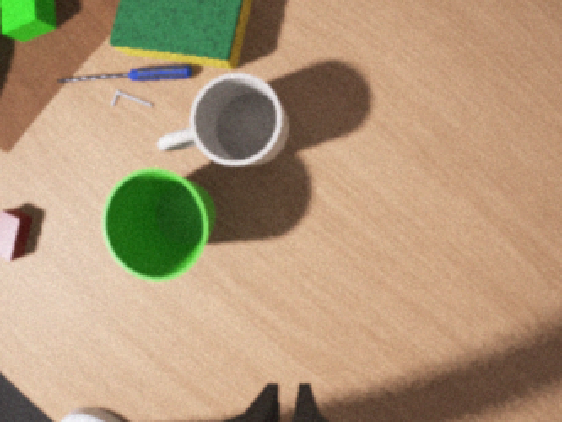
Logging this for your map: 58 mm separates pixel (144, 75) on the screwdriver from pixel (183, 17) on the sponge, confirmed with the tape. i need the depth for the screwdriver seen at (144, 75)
around 351 mm
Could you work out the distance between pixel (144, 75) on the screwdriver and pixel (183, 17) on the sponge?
58 mm
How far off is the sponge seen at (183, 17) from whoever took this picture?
around 319 mm
